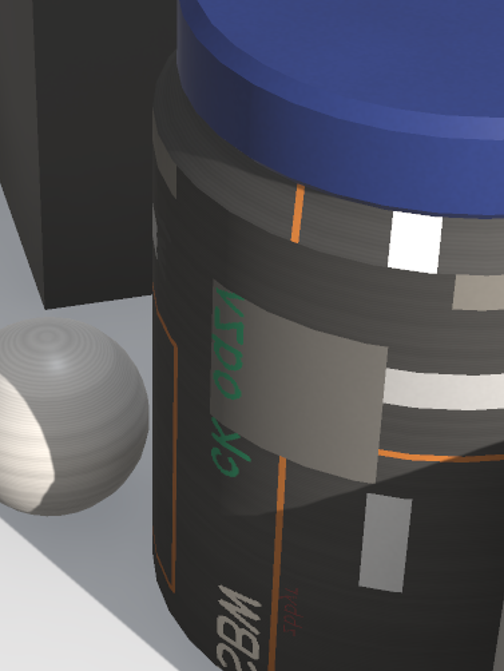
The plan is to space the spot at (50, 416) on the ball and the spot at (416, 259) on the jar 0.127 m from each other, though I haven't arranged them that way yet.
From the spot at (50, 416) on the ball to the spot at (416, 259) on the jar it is 0.096 m.
